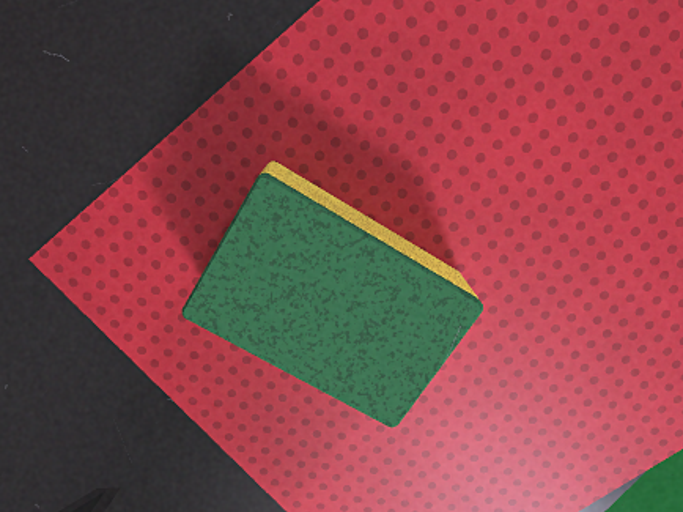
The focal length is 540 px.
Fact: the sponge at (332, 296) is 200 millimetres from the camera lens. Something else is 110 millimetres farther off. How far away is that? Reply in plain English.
That would be 310 millimetres.
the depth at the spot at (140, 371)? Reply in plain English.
The scene depth at the spot at (140, 371) is 250 millimetres.
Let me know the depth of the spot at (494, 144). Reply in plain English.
The scene depth at the spot at (494, 144) is 223 millimetres.
